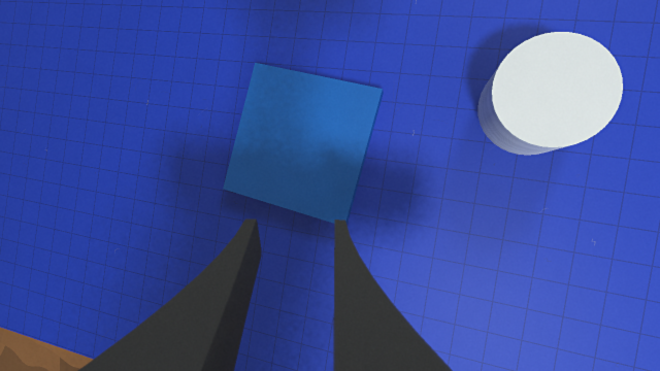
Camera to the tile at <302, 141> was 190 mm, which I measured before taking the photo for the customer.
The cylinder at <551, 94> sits 139 mm from the camera.
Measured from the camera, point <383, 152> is 187 mm away.
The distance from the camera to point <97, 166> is 233 mm.
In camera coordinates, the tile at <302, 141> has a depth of 190 mm.
